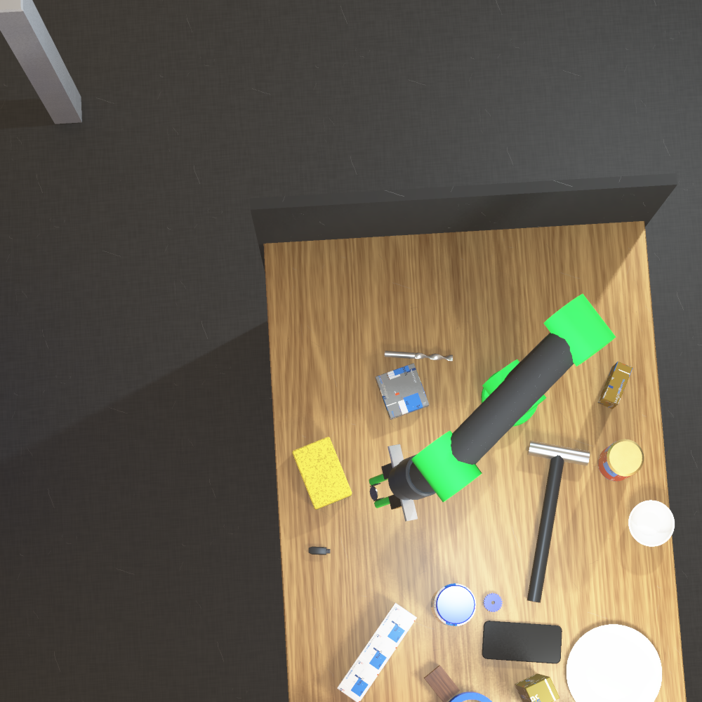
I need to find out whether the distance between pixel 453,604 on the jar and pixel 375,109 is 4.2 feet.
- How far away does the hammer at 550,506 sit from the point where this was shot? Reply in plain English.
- 10.8 feet, roughly.
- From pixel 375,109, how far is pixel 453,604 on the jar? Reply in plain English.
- That's roughly 5.3 feet.
